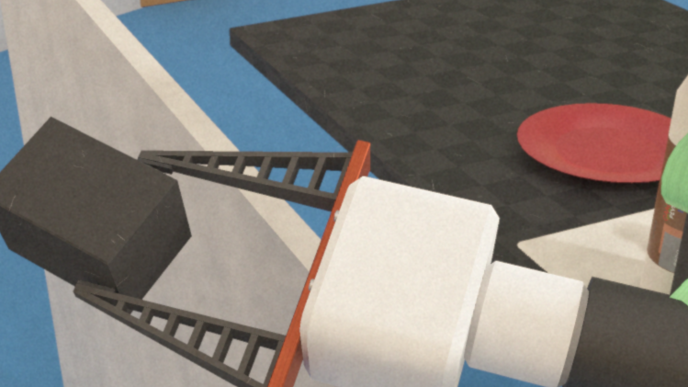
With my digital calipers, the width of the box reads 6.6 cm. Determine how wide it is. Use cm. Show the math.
Actual size = 6.6 cm (given)
No estimate is needed, so the answer is 6.6 cm.
